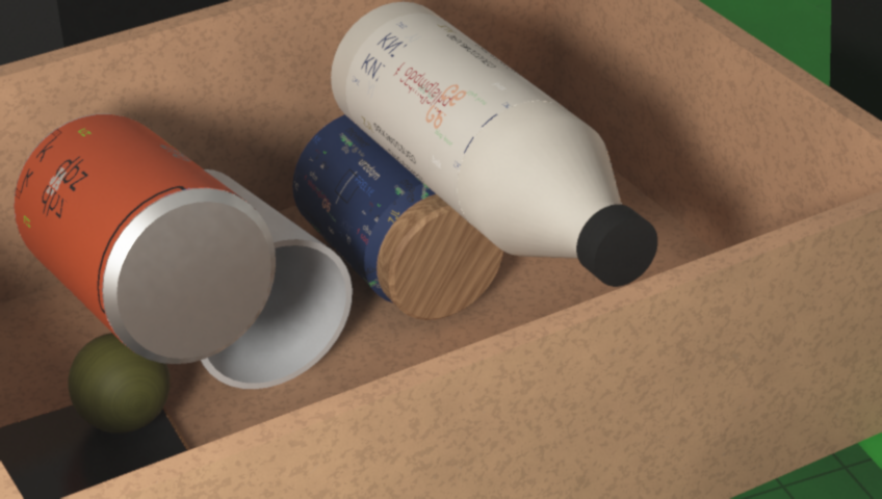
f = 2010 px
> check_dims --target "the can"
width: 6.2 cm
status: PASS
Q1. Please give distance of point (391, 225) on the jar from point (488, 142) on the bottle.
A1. 8.4 cm

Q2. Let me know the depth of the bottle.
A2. 71 cm

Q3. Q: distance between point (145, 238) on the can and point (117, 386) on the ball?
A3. 7.5 cm

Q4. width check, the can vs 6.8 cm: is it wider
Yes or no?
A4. no

